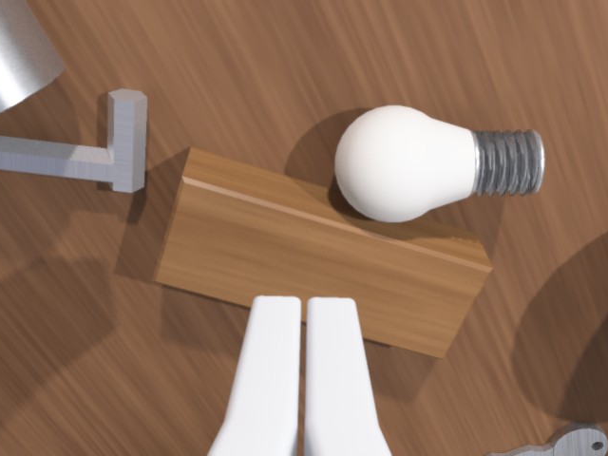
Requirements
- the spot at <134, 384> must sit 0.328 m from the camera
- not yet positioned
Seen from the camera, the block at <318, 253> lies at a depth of 0.184 m.
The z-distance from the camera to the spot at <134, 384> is 0.231 m.
